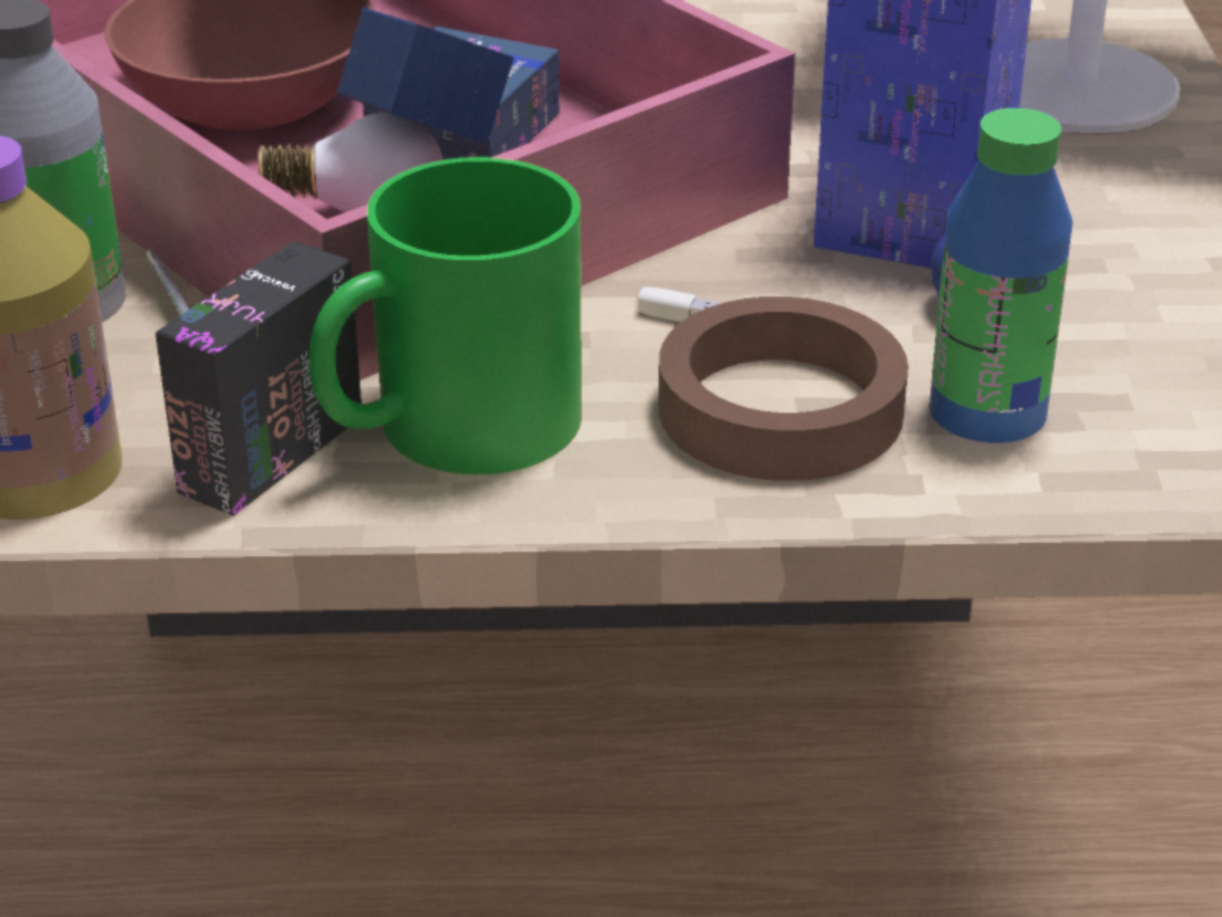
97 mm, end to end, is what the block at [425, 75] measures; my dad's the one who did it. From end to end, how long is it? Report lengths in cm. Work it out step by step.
True span ~ 9.7 cm (given)
Answer: 9.7 cm
